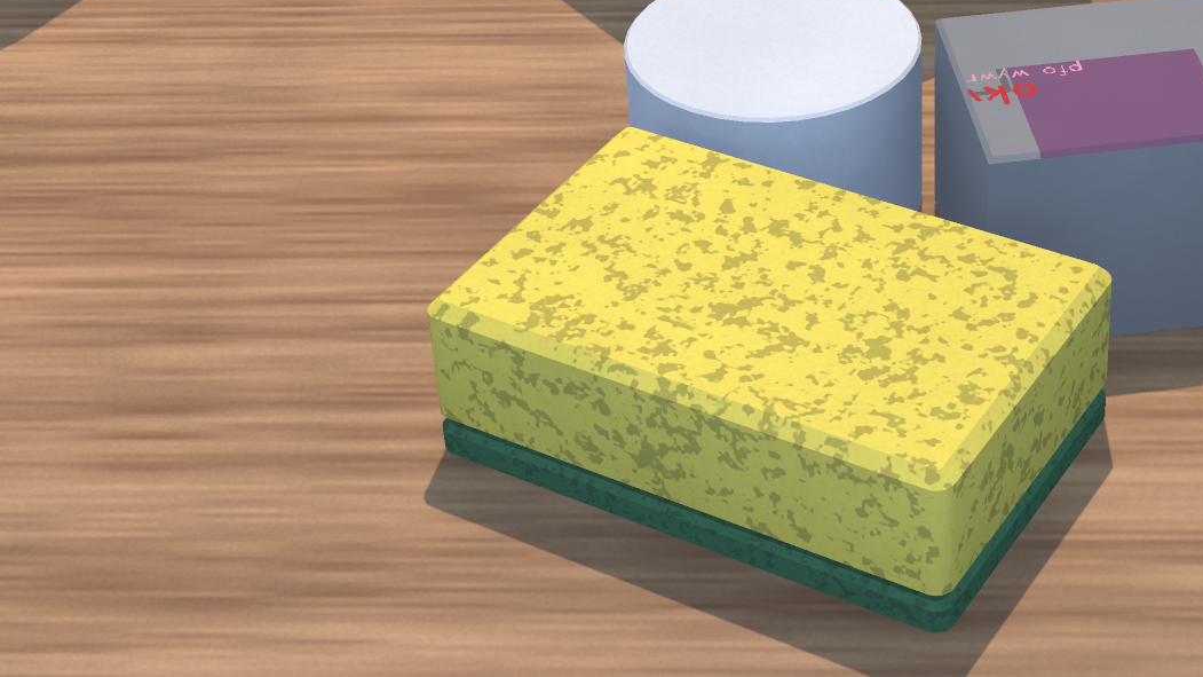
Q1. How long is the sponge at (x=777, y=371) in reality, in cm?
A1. 9.2

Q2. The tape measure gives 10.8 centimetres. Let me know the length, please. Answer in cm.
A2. 10.8

